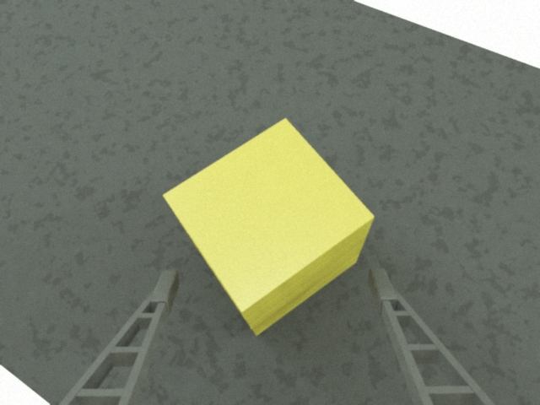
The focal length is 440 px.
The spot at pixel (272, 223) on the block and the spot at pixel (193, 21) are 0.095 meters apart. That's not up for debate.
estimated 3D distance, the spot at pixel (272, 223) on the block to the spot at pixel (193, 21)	0.095 meters.
